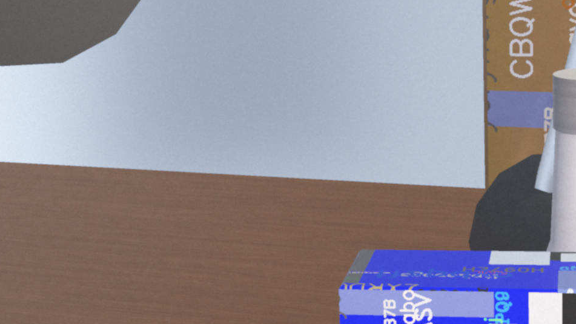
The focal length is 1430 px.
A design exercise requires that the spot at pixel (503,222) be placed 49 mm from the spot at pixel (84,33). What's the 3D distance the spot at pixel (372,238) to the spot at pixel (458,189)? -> about 748 mm
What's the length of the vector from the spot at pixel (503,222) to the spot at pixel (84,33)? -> about 272 mm
